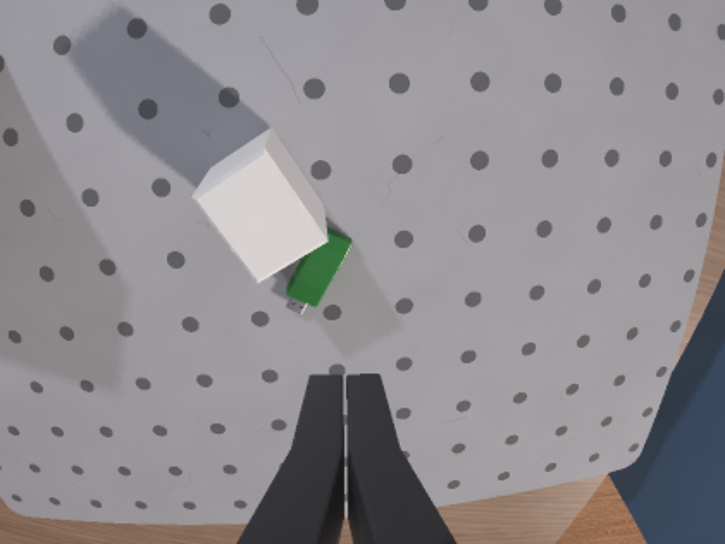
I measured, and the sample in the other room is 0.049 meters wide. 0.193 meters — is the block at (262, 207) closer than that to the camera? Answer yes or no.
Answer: yes
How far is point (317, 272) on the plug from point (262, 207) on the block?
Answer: 0.056 meters
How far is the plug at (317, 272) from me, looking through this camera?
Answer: 0.21 meters
